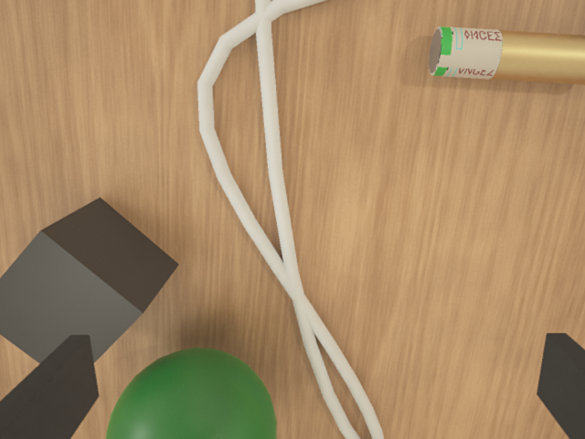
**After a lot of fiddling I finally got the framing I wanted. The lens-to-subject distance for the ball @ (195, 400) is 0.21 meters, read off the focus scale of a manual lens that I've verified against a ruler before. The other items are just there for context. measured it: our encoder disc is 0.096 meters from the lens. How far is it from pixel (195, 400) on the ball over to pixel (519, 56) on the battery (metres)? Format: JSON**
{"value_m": 0.21}

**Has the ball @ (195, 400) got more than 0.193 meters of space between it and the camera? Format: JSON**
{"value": true}

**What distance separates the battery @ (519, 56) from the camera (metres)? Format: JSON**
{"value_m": 0.197}

